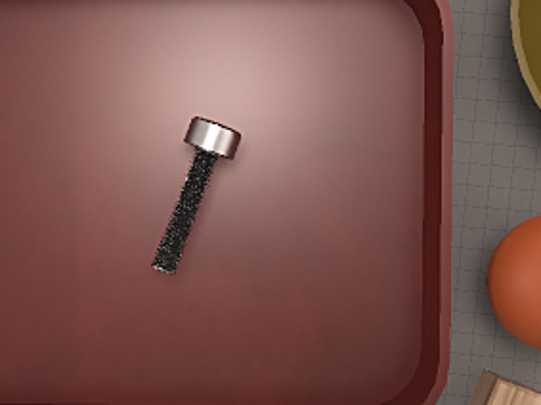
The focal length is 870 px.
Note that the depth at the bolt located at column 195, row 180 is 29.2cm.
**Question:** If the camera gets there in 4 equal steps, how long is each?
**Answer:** 7.3cm

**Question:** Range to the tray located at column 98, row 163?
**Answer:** 30.4cm

